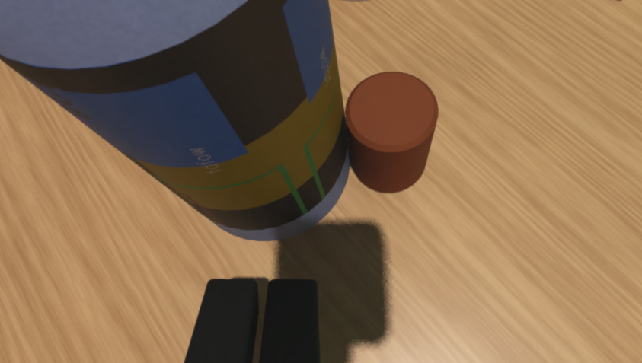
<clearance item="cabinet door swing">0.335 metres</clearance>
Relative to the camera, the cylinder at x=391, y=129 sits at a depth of 0.116 metres.
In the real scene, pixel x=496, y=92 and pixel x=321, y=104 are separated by 0.087 metres, point to point.
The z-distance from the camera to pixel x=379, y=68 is 0.164 metres.
